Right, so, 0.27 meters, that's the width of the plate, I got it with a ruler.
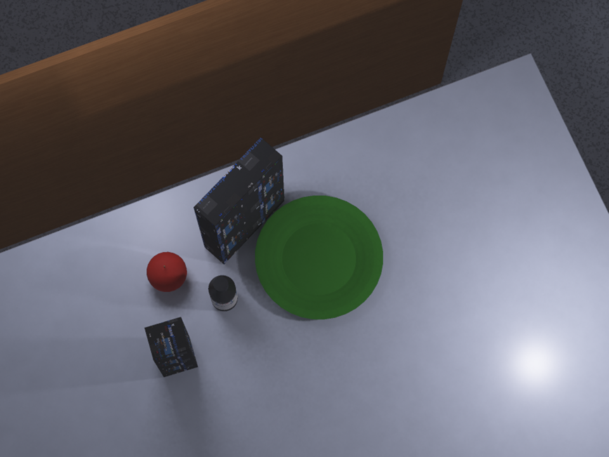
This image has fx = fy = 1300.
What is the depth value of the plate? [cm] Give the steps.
Physical span = 27.0 cm, as given
Edges: (255, 257), (382, 257)
Span in the image = 382 − 255 = 127 px
Depth = focal length × physical span / span in the image = 1300 × 27.0 / 127 = 276.4 cm
